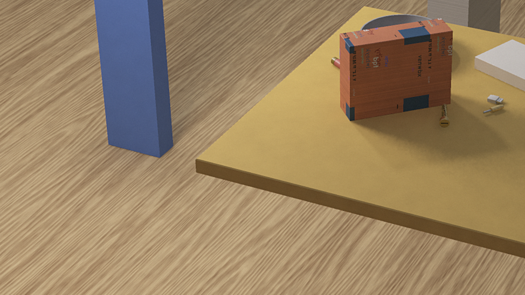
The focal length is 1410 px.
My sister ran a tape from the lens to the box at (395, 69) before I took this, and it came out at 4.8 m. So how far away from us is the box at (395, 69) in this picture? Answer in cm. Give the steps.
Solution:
Distance from the camera = 480.0 cm, as given
Answer: 480.0 cm
